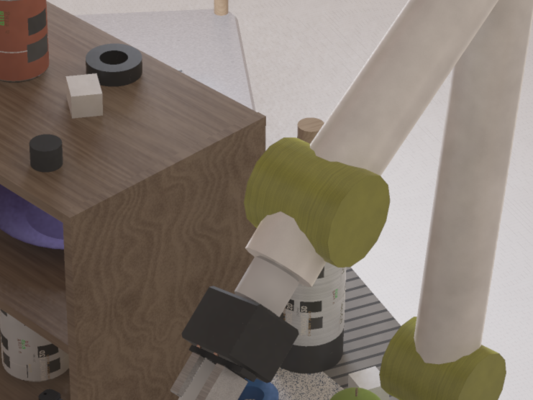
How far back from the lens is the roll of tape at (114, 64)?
About 2.53 m.
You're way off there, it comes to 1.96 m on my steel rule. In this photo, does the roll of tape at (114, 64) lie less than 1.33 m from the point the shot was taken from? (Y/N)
N.
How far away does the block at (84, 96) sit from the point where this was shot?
About 1.88 m.
